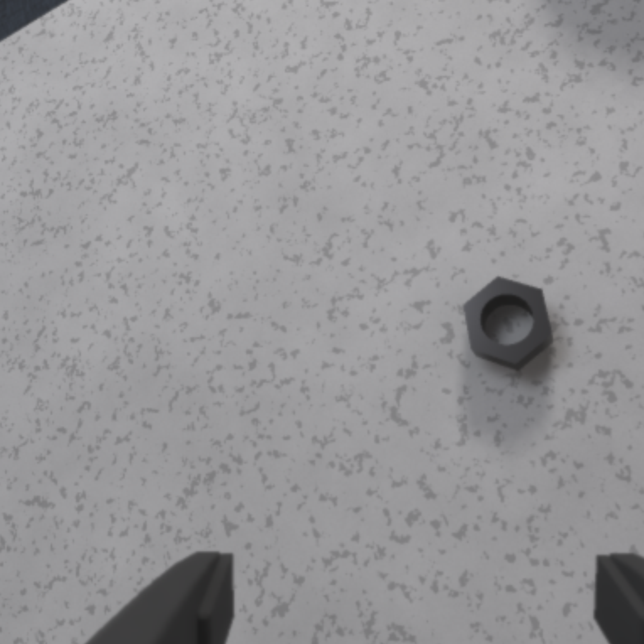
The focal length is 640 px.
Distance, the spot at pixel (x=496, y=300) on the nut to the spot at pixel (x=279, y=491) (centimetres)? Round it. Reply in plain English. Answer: Looks like 10 cm.
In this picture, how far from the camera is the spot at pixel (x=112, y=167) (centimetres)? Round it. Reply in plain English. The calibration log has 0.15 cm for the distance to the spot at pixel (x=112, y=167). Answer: Roughly 29 cm. The 0.15 cm figure must have the wrong number or unit.
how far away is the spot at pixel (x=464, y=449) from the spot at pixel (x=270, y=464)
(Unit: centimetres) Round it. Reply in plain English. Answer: Looks like 7 cm.
